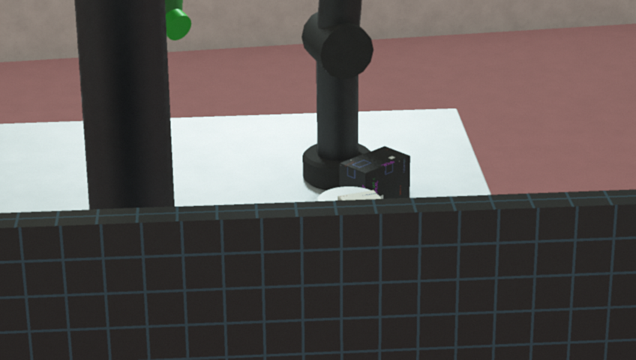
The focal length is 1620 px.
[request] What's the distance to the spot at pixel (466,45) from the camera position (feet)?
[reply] about 16.7 ft
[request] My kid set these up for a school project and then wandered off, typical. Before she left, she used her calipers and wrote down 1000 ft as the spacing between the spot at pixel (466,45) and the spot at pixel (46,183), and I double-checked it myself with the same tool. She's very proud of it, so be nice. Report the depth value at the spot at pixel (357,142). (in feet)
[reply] about 6.7 ft
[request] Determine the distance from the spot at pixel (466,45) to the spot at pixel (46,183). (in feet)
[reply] It looks closer to 10.5 ft, so I'd double-check that 1000 ft.
